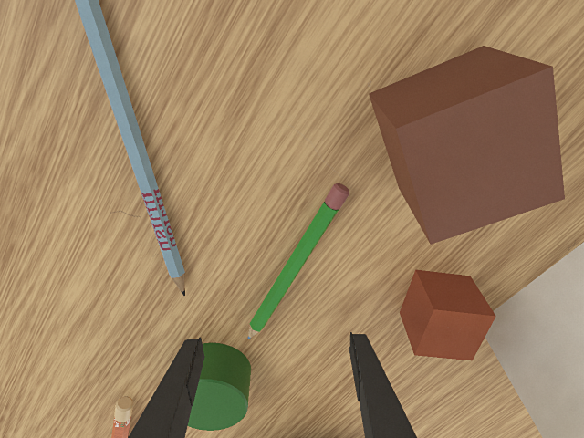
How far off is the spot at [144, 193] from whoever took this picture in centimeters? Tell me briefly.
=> In camera coordinates, the spot at [144, 193] has a depth of 16.6 cm.
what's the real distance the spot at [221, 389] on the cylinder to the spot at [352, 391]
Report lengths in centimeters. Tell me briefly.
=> From the spot at [221, 389] on the cylinder to the spot at [352, 391] it is 8.4 cm.
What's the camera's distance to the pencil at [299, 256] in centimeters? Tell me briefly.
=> The distance from the camera to the pencil at [299, 256] is 18.3 cm.
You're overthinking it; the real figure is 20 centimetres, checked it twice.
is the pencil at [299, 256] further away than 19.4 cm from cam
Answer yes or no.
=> yes
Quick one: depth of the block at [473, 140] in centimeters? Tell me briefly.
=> The block at [473, 140] sits 13 cm from the camera.
